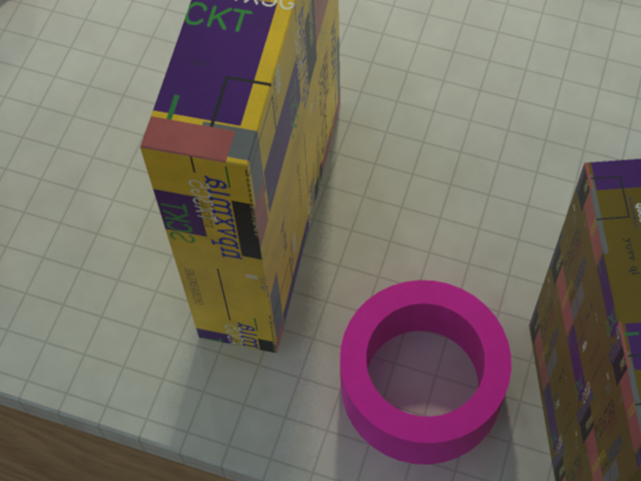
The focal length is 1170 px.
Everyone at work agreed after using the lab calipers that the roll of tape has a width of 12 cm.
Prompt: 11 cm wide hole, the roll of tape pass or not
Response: no

